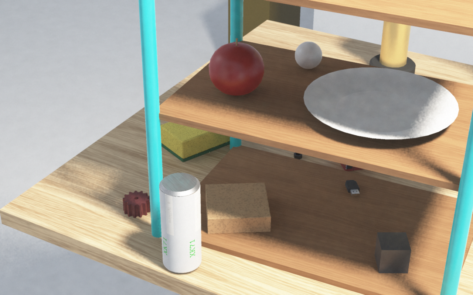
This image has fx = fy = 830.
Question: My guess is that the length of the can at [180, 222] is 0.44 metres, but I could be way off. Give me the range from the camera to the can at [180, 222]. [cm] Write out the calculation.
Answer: Actual span ≈ 13.9 cm
Edge pixels: (179, 172), (181, 273)
Apparent span = √((181 - 179)² + (273 - 172)²) = 101 px
Depth = focal length · actual span / apparent span = 830 · 13.9 / 101 = 114.2 cm
